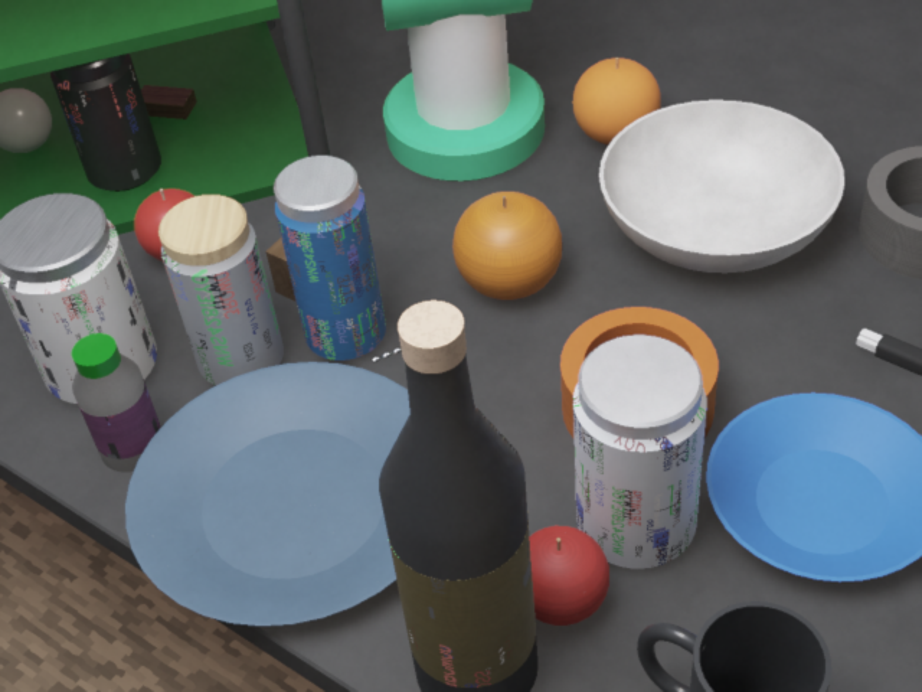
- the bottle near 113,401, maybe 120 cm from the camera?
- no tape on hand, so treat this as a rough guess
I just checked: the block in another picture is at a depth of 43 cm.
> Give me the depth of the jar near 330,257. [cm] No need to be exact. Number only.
93
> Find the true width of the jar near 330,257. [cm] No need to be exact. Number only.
6
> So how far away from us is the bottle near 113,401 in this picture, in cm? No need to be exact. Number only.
90
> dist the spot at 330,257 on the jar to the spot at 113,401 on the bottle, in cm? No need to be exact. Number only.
18
